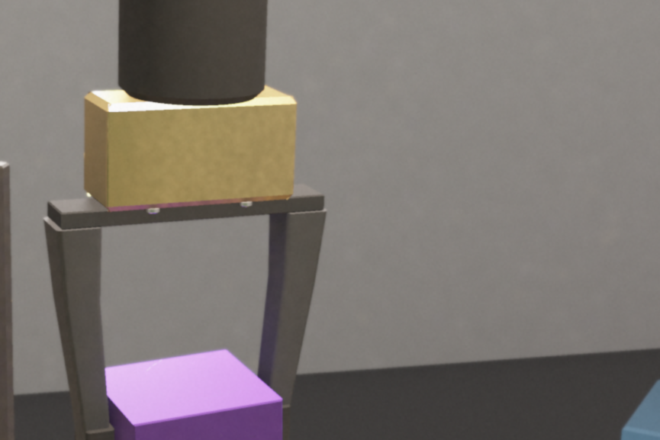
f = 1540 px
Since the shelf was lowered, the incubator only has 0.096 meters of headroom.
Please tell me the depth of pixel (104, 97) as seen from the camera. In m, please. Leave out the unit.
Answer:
0.516
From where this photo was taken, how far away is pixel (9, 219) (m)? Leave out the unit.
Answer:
0.68
